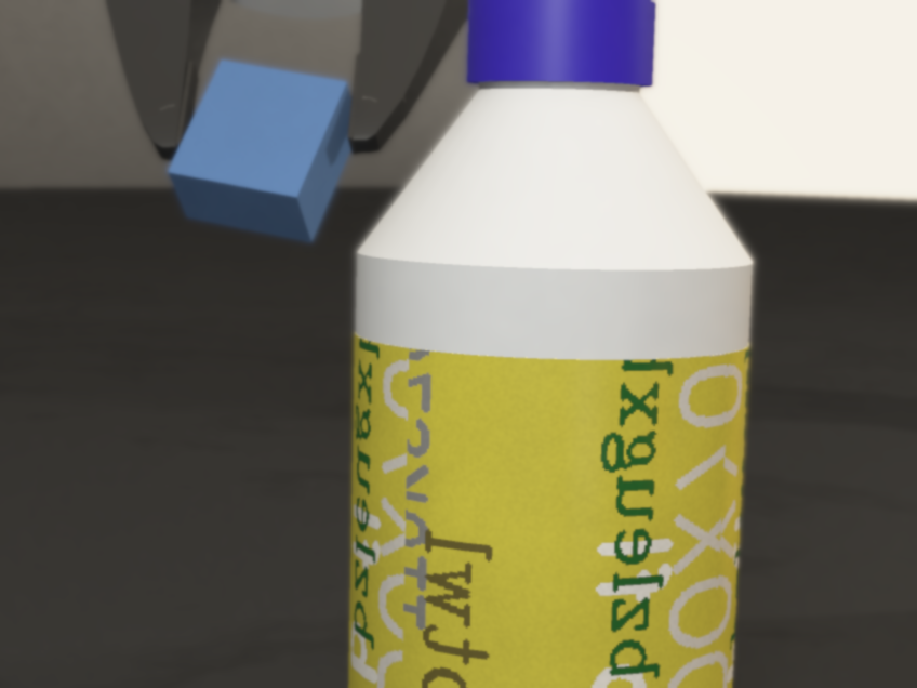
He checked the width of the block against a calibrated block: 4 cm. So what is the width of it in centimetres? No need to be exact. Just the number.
4
